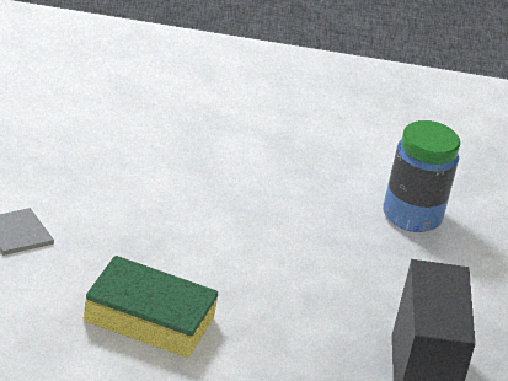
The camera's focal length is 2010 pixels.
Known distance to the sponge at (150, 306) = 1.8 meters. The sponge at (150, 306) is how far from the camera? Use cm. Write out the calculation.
Distance from the camera = 180.0 cm (your figure)
There's nothing to calculate: the depth is 180.0 cm.
